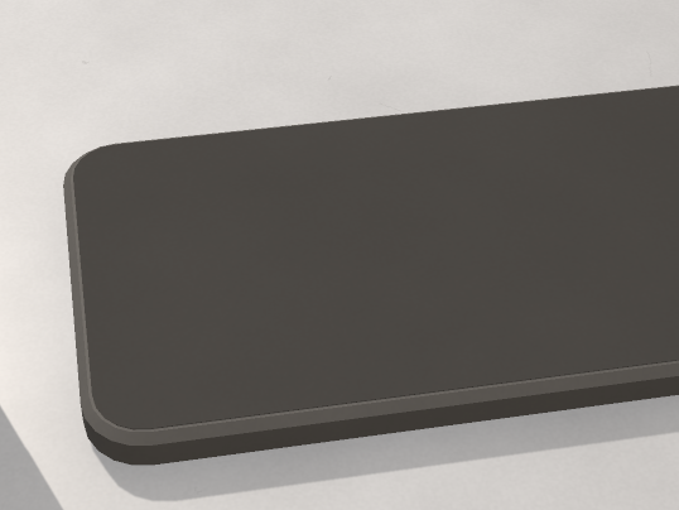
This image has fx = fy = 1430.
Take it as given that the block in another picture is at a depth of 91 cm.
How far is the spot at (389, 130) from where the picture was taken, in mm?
I'd say 276mm.
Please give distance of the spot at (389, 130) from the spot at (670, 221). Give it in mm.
56mm
